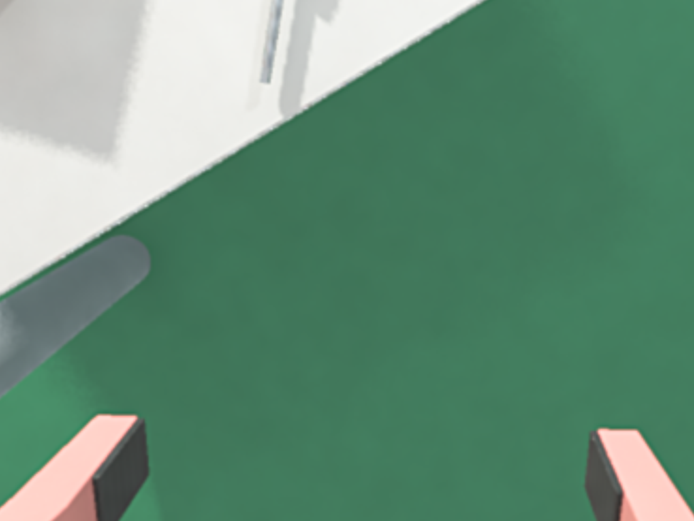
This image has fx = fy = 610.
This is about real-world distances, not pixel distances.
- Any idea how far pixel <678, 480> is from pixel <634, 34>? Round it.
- 87 centimetres.
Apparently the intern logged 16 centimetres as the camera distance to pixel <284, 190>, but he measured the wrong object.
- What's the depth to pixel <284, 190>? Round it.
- 108 centimetres.
